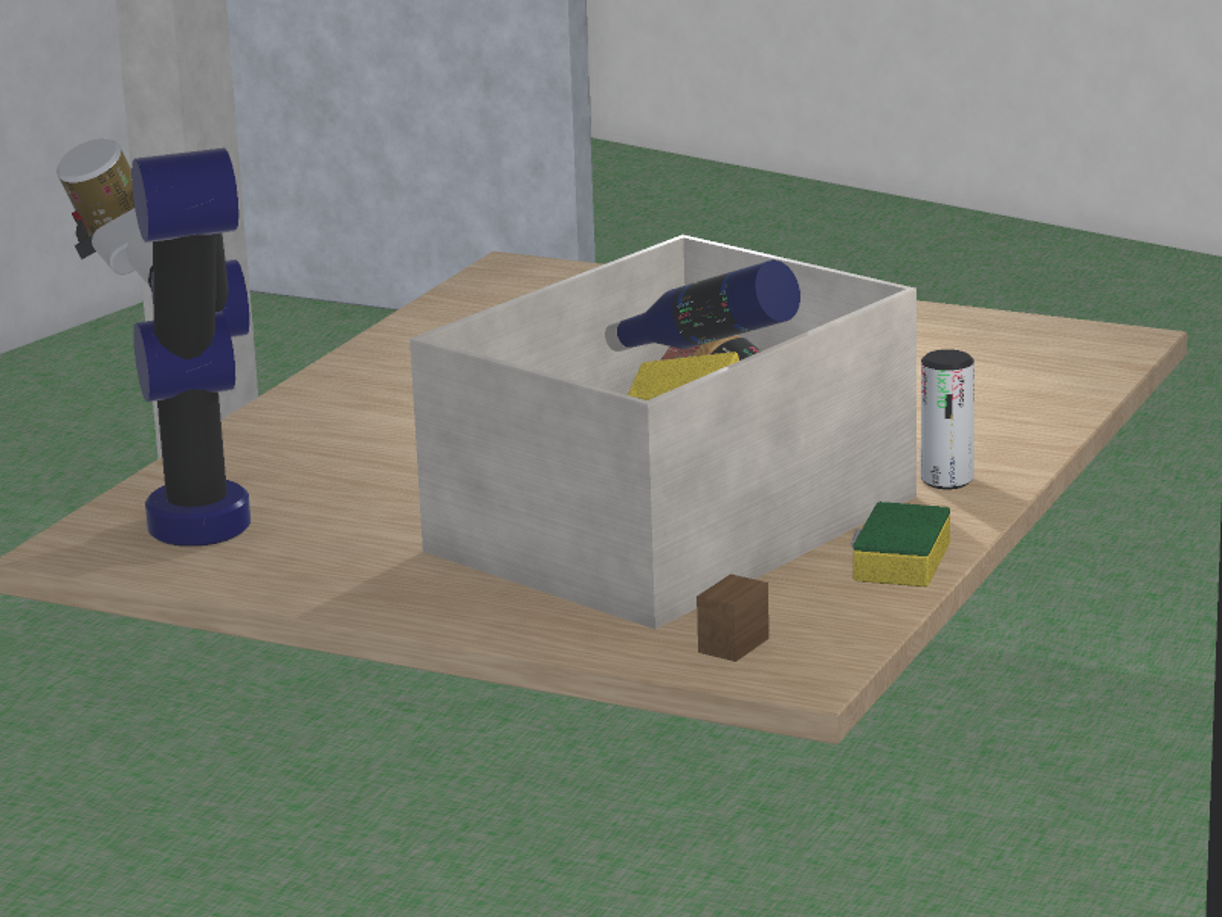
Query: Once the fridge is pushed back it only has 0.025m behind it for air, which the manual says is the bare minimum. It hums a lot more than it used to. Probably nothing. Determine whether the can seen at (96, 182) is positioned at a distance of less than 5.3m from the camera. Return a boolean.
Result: true
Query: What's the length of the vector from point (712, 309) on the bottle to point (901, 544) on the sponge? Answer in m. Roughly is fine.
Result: Looks like 0.3m.
